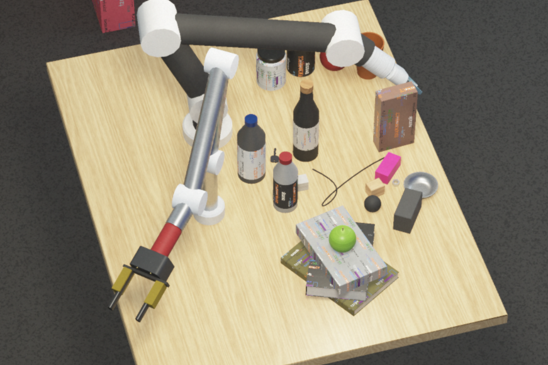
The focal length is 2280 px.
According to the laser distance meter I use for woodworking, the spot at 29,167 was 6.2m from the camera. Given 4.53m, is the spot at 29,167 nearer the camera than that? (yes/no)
no
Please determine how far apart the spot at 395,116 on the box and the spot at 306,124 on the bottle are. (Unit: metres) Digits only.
0.21
